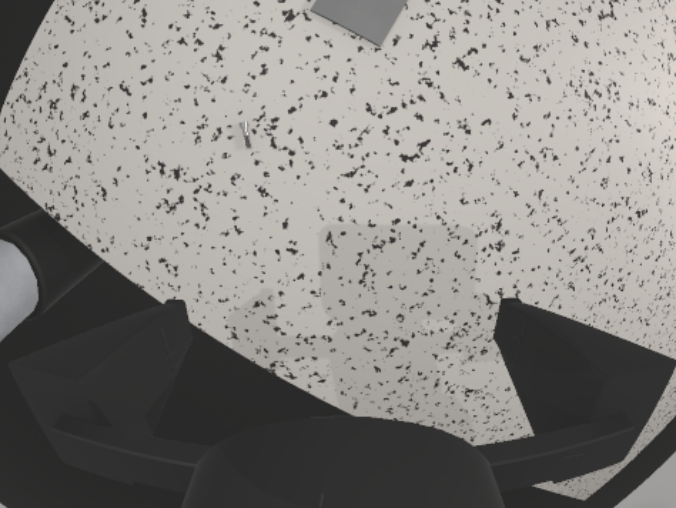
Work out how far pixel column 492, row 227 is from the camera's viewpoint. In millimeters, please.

270

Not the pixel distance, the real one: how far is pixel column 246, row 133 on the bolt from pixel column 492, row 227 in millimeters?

196

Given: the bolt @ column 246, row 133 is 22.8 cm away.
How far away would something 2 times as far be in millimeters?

456

